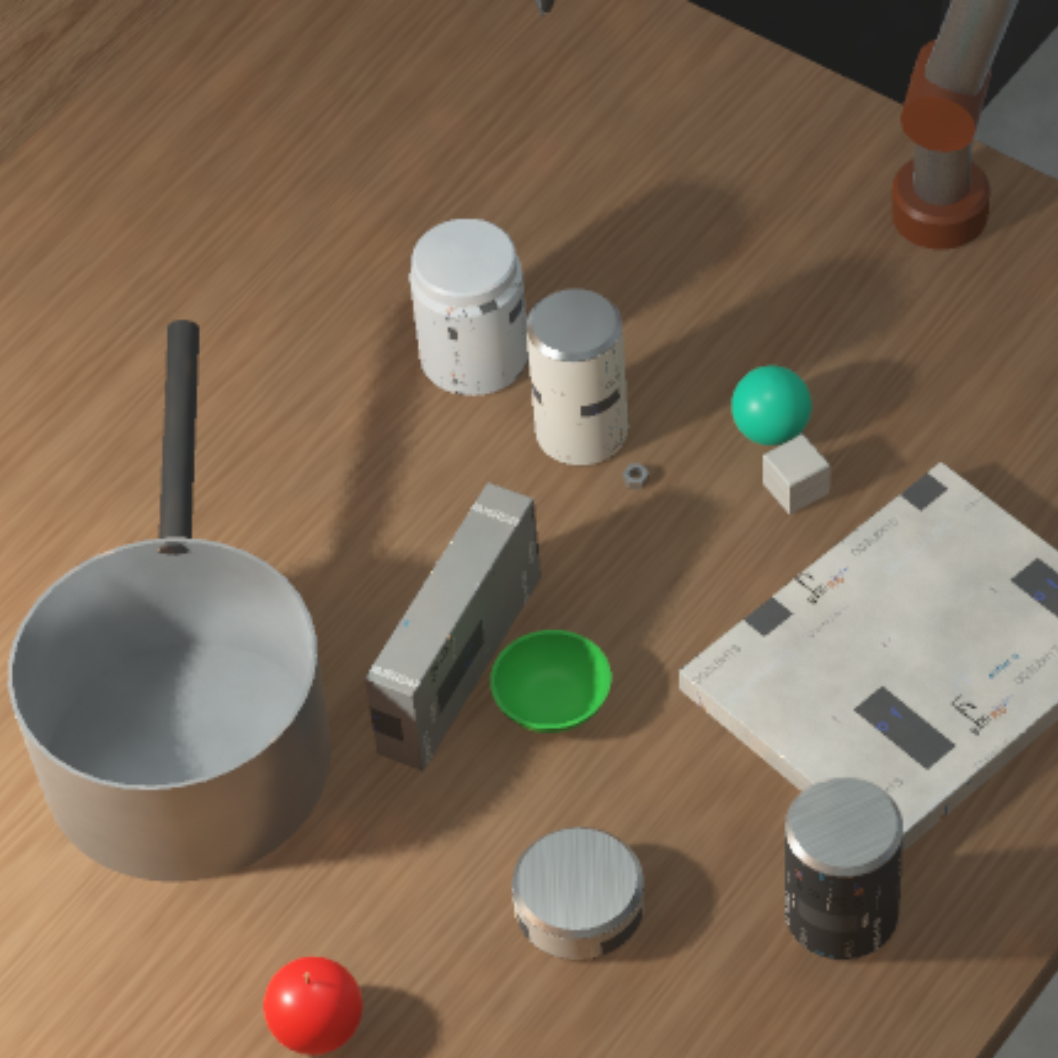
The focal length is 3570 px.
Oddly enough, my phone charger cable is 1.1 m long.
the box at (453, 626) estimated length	0.2 m
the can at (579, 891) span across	0.08 m
